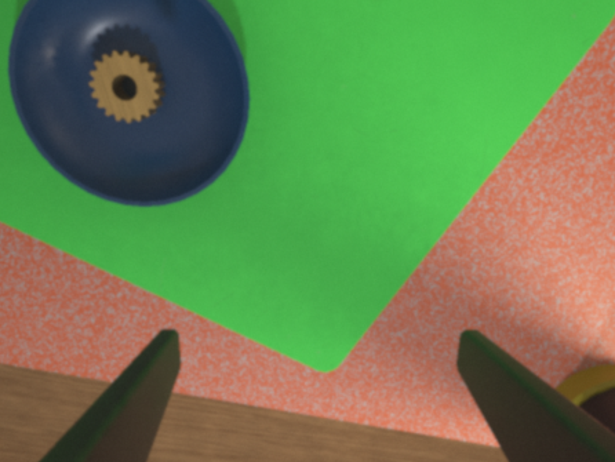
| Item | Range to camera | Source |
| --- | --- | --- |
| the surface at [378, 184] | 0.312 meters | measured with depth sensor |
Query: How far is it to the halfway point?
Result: That would be 0.156 meters.
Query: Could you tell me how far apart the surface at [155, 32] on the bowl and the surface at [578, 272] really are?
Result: I get 0.368 meters.
